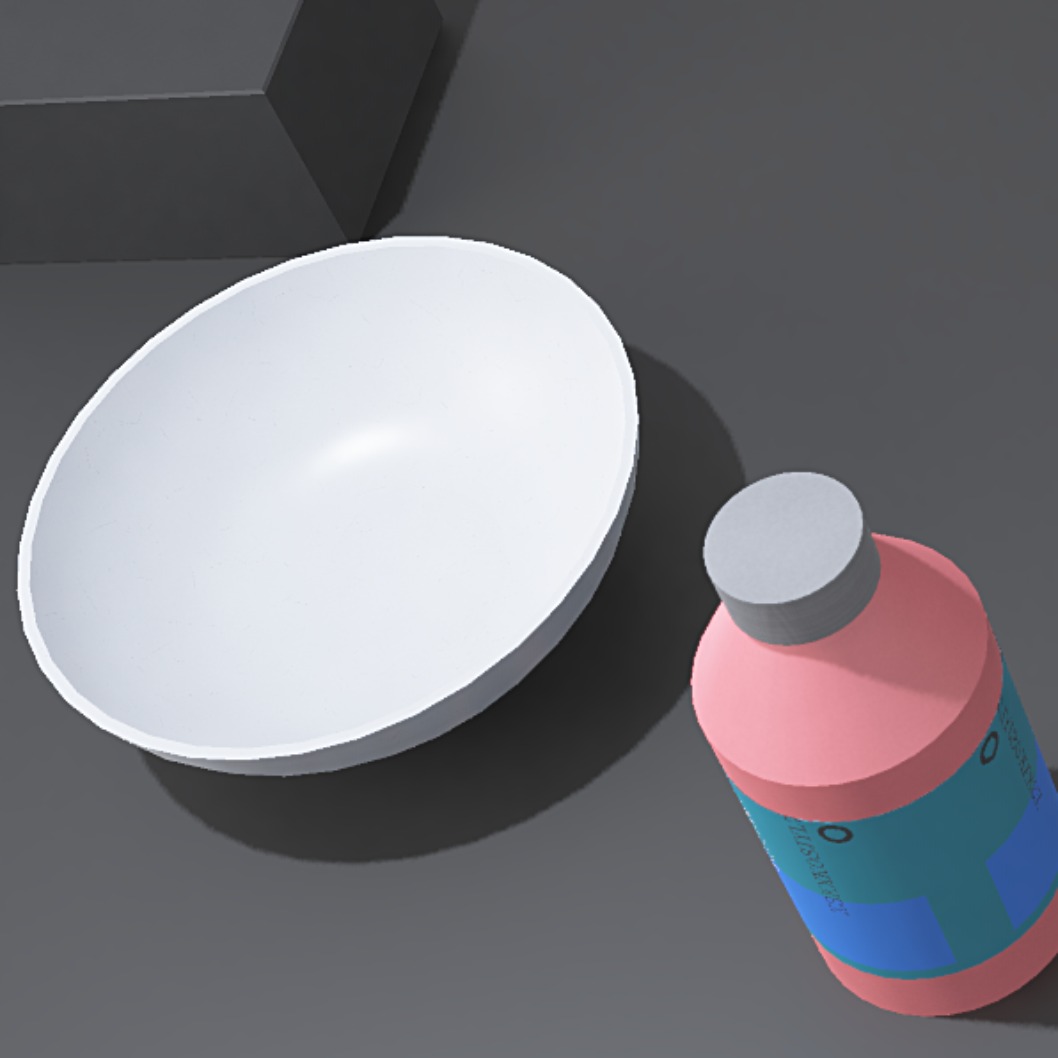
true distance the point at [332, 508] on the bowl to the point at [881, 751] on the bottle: 9.4 inches
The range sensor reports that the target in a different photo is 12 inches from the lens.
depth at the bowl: 32.1 inches
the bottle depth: 24.4 inches
